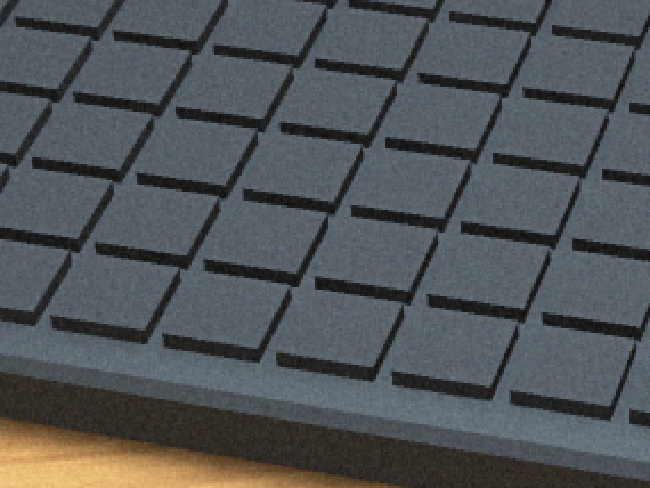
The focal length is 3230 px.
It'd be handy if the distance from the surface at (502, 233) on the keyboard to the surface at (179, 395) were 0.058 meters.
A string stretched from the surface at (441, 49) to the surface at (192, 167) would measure 0.052 meters.
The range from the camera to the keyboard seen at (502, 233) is 0.528 meters.
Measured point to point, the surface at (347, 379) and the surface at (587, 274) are 0.043 meters apart.
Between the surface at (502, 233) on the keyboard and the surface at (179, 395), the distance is 0.061 meters.
